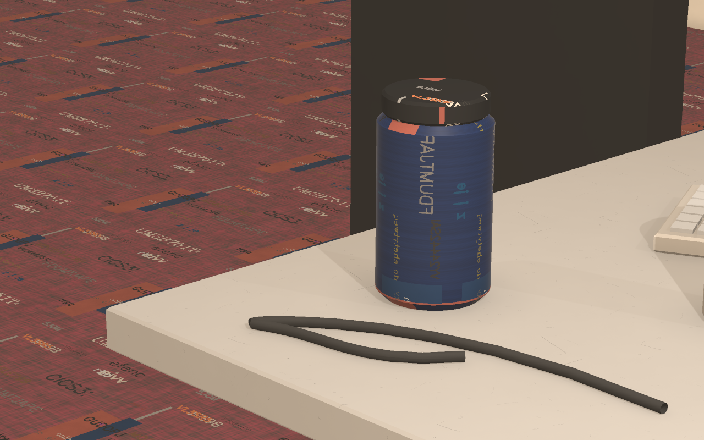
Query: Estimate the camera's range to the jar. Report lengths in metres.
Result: 1.26 m
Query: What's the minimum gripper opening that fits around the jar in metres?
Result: 0.08 m
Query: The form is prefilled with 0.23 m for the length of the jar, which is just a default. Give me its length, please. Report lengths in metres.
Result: 0.15 m
